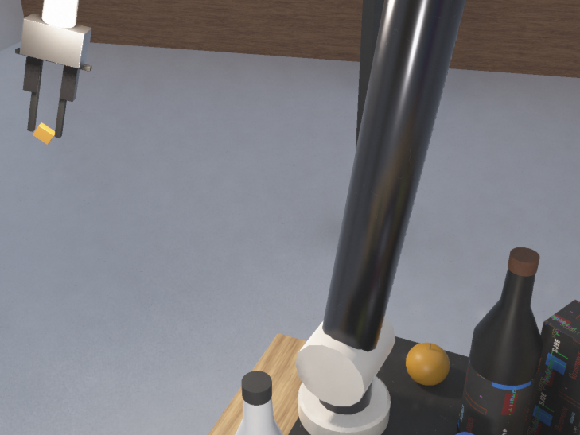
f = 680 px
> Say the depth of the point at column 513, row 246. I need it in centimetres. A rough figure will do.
239cm
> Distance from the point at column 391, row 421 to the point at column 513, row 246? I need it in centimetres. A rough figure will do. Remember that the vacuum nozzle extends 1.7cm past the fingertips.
161cm
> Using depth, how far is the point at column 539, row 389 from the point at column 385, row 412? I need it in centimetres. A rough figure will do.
19cm
